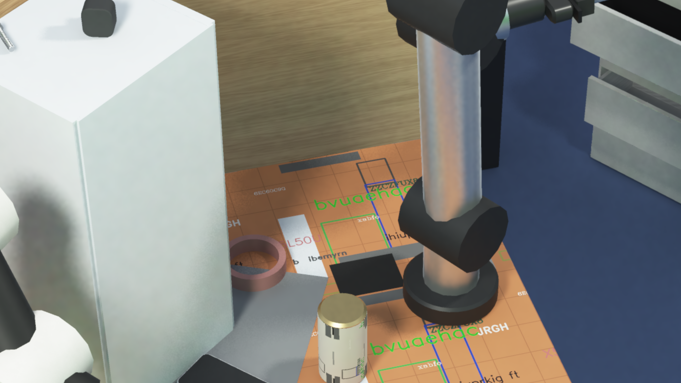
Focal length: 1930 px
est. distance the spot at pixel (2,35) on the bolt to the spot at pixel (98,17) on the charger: 0.12 metres
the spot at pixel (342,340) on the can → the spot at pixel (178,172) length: 0.33 metres
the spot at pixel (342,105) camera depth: 3.11 metres
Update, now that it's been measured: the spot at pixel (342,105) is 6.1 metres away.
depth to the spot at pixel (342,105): 6.1 metres
